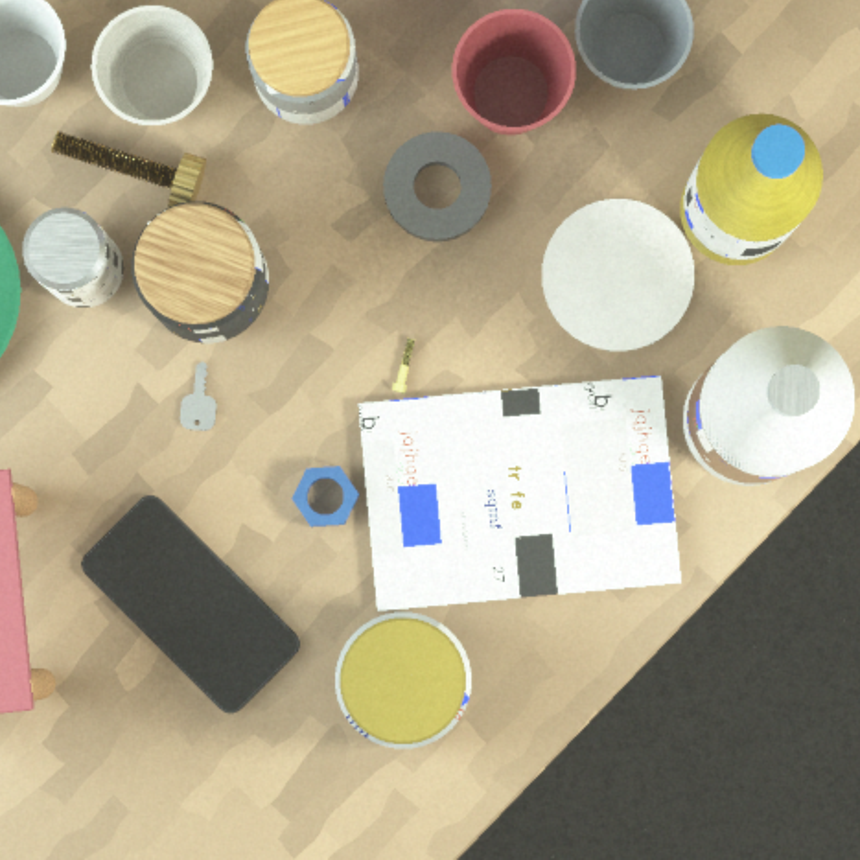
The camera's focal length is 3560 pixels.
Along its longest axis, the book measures 0.2 m.
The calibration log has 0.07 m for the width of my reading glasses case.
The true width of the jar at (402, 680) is 0.09 m.
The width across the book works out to 0.14 m.
